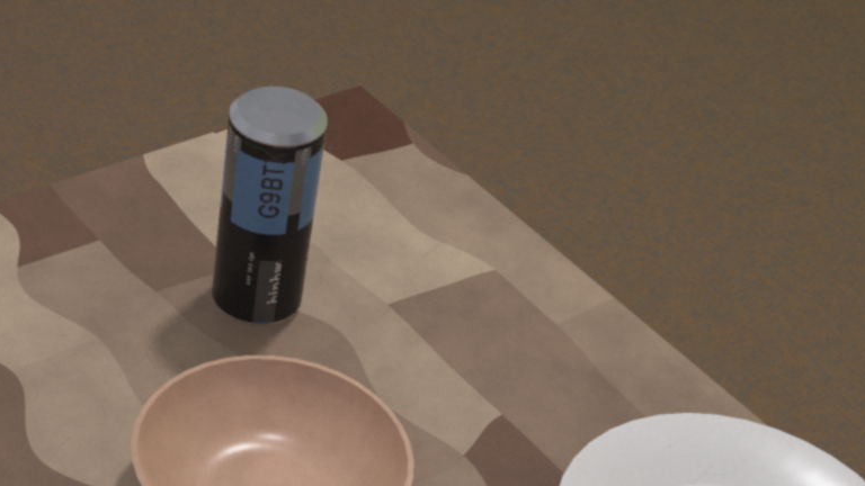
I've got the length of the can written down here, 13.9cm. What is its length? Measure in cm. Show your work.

Actual size ≈ 13.9 cm (your figure)
There's nothing to calculate: the length is 13.9 cm.
